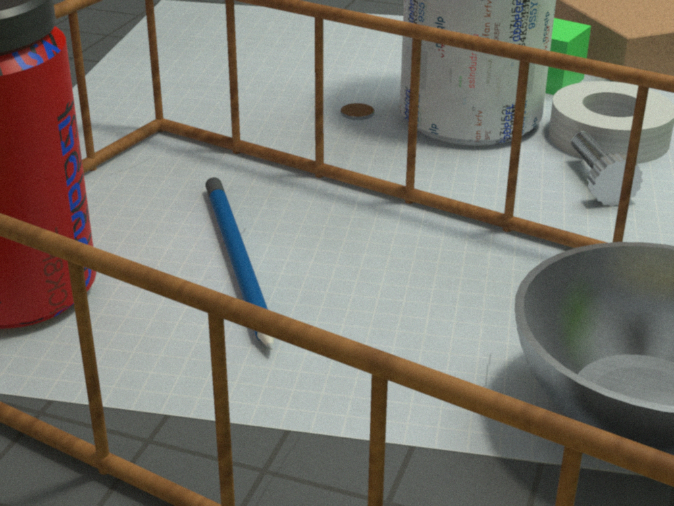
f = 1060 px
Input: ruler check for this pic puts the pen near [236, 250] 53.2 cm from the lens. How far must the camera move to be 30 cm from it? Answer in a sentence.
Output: That would be 23.2 cm.
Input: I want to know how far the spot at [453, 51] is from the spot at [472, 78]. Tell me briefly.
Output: 2 cm
